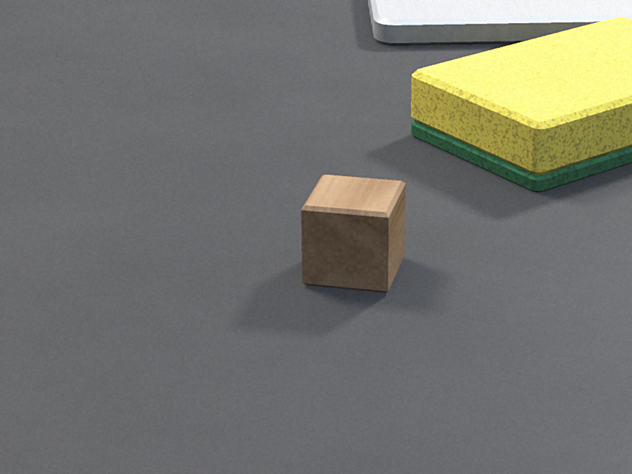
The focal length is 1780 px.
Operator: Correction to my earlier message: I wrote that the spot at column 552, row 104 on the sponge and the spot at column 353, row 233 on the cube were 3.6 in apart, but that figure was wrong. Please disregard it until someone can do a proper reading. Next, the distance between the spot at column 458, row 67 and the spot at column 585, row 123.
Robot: Estimated: 2.5 in.
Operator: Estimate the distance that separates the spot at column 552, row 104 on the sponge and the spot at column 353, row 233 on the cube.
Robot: Roughly 4.6 in.
